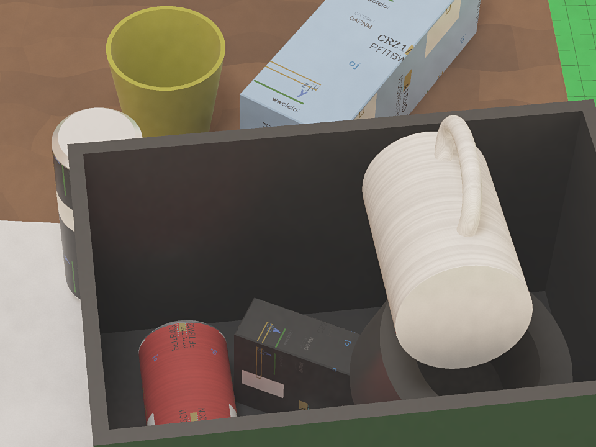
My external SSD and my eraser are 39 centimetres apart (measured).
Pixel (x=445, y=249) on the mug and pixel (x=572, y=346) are 21.3 centimetres apart.
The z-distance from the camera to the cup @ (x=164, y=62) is 128.5 centimetres.
